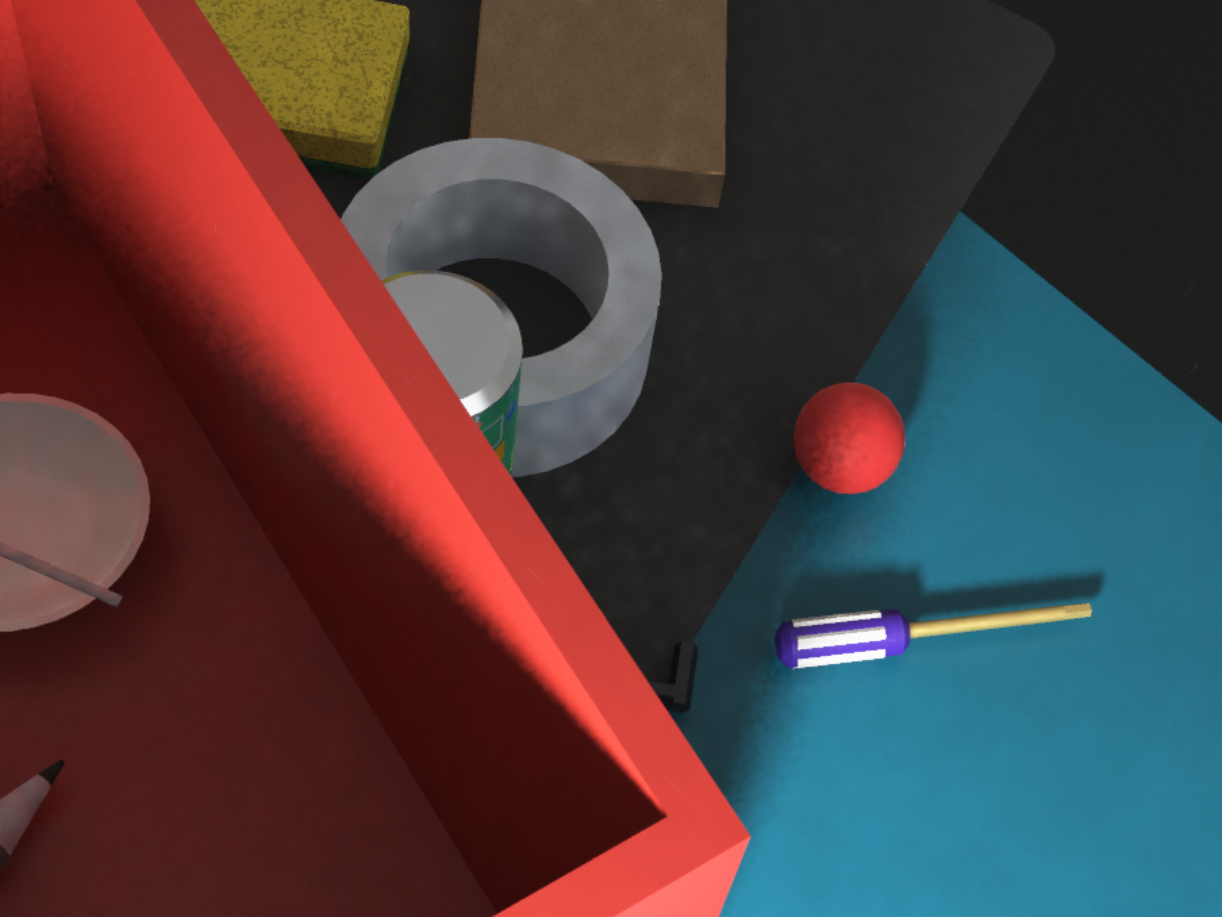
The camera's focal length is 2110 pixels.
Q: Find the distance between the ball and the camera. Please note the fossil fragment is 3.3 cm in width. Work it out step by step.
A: Real size: about 3.8 cm
Edge pixels: (810, 399), (888, 476)
Apparent size = sqrt((888 - 810)^2 + (476 - 399)^2) = 110 px
Depth = focal length * real size / apparent size = 2110 * 3.8 / 110 = 72.9 cm
